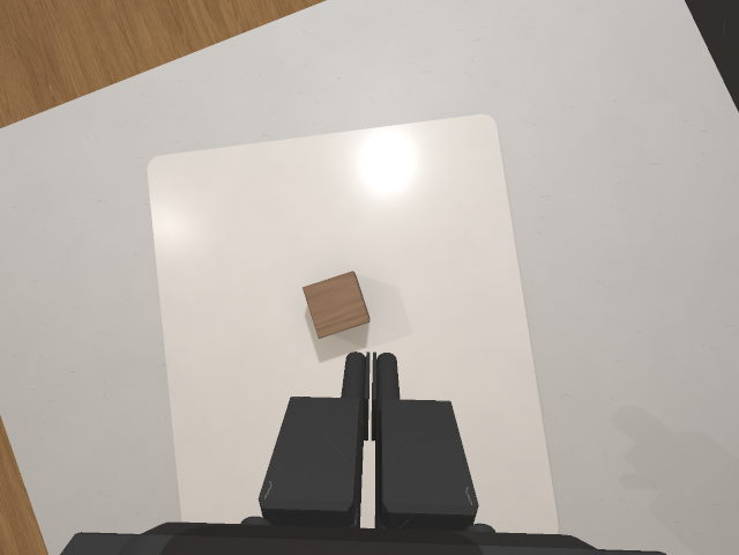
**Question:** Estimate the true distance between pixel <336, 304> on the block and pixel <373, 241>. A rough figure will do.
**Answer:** 0.08m.

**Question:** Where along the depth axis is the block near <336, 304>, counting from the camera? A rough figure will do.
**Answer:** 0.26m.

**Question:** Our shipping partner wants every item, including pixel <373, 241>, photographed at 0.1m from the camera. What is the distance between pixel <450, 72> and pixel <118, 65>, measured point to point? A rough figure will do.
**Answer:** 1.56m.

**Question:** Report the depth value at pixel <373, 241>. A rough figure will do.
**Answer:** 0.31m.

